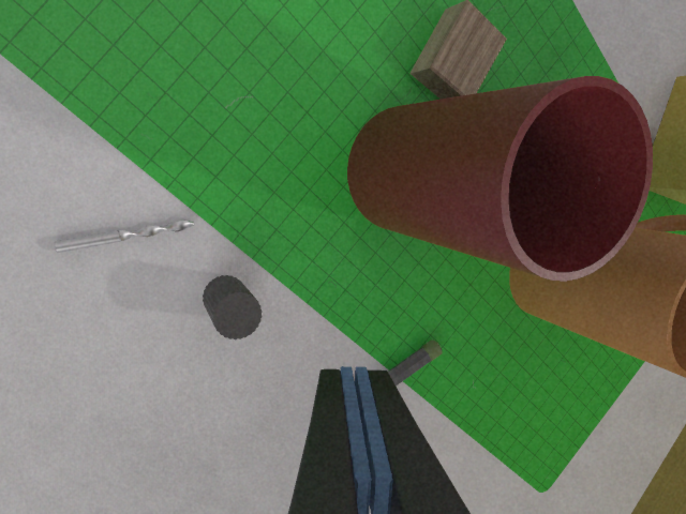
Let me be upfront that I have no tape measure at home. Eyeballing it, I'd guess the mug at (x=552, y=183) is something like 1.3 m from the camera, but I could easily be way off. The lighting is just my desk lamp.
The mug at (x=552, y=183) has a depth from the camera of 0.209 m.
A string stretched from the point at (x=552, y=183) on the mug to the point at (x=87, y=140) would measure 0.201 m.
